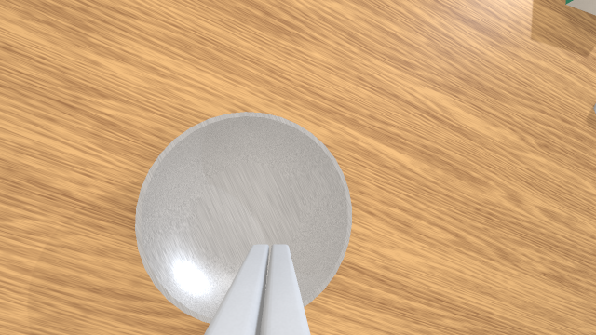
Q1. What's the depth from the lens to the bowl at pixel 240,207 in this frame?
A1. Approximately 19.9cm

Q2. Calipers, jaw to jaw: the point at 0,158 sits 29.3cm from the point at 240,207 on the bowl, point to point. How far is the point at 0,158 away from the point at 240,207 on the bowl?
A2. 29.3cm

